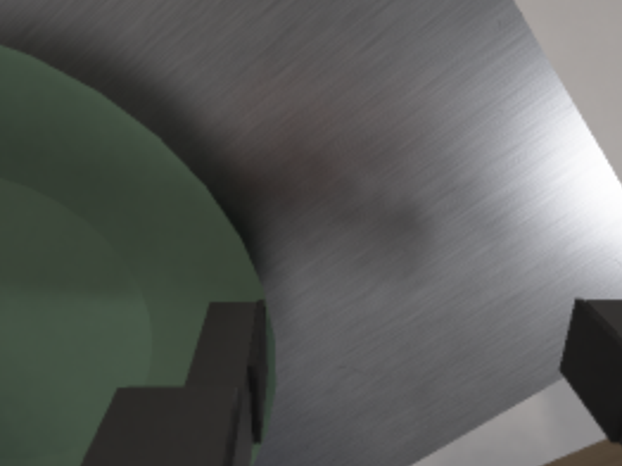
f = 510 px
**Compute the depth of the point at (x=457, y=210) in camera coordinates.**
About 6.3 inches

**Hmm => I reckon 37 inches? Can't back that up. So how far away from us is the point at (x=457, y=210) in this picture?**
About 6.3 inches

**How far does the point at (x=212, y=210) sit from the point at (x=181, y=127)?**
About 1.2 inches

